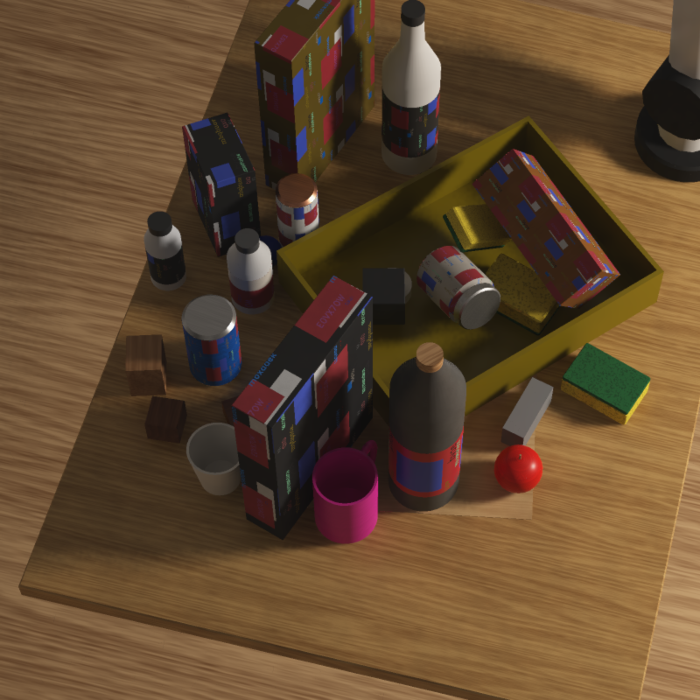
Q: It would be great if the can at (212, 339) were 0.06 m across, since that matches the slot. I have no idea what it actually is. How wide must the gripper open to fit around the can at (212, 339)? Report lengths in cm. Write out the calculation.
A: Depth ≈ 235.0 cm
Endpoints: (185, 343), (238, 337)
Apparent size = sqrt((238 - 185)^2 + (343 - 337)^2) = 53 px
Focal length ≈ 1920 px
Actual size = depth * apparent size / focal length = 235.0 * 53 / 1920 = 6.5 cm
